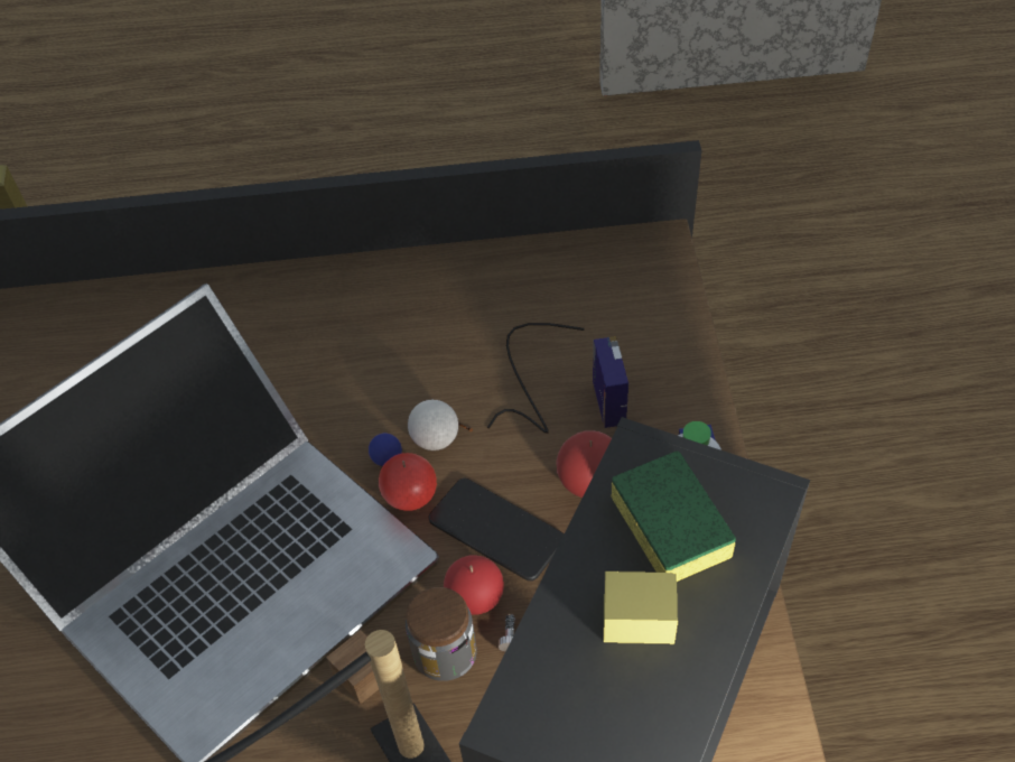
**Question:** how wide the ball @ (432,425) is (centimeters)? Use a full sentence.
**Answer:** The ball @ (432,425) measures 5.8 centimetres across.

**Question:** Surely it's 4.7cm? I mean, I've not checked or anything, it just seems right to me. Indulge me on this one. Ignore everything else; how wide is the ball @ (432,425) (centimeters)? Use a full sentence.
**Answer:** Edge to edge, the ball @ (432,425) spans 5.8 centimetres.

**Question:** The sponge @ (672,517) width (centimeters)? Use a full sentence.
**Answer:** Edge to edge, the sponge @ (672,517) spans 7.9 centimetres.

